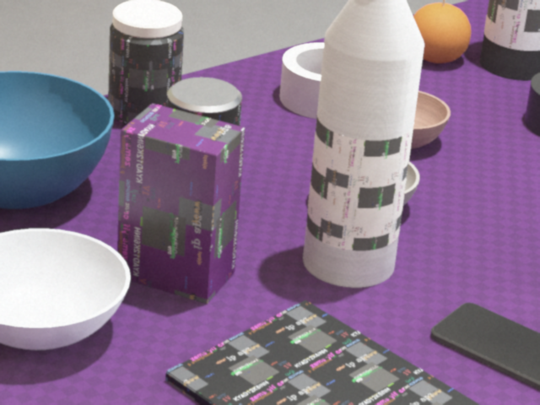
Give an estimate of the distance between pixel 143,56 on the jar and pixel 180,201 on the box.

roughly 0.33 m

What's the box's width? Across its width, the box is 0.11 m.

0.11 m

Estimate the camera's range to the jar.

roughly 1.65 m

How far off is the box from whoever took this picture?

roughly 1.37 m

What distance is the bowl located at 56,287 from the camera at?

roughly 1.39 m

